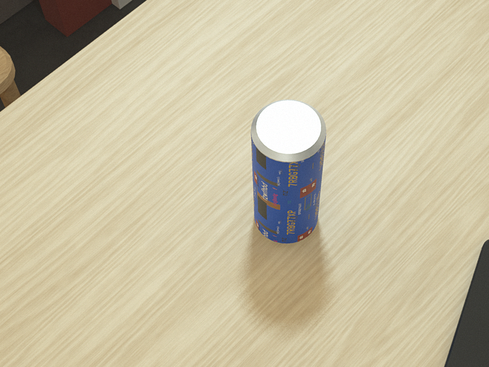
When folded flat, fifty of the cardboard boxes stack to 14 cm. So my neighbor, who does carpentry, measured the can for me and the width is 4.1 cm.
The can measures 4.1 cm across.
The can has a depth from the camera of 46.4 cm.
